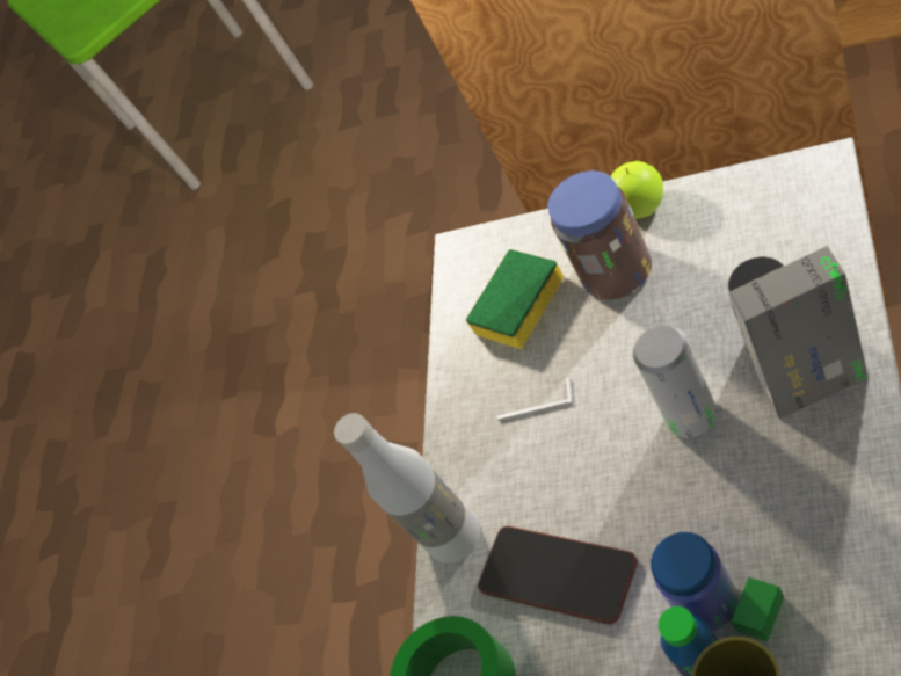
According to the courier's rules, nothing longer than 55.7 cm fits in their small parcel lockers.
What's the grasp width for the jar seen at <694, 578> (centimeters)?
5.7

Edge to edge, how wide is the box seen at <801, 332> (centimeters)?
10

